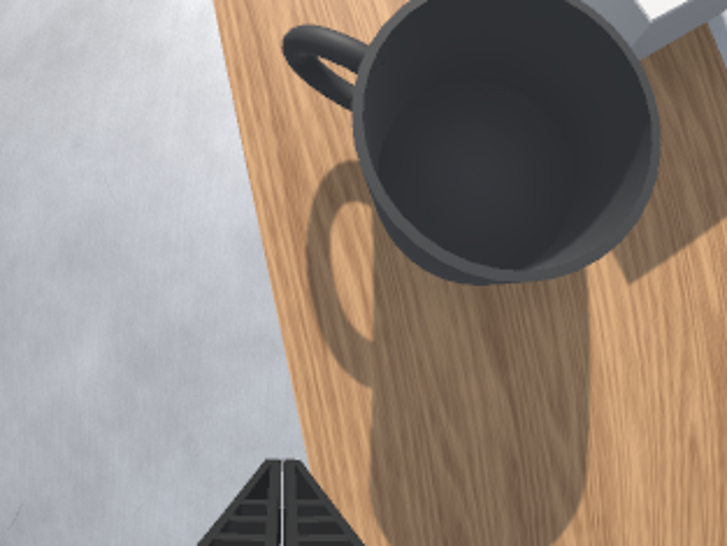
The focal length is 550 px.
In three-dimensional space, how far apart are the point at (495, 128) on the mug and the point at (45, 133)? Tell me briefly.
roughly 21.6 cm
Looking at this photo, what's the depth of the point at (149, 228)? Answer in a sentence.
It's 23.1 cm away.
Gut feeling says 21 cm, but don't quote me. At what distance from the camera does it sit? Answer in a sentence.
I'd say 23.1 cm.
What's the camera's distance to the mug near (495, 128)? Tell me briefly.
21.6 cm, roughly.
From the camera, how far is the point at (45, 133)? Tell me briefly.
23.7 cm or so.
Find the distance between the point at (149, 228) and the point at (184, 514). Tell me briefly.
About 13.3 cm apart.
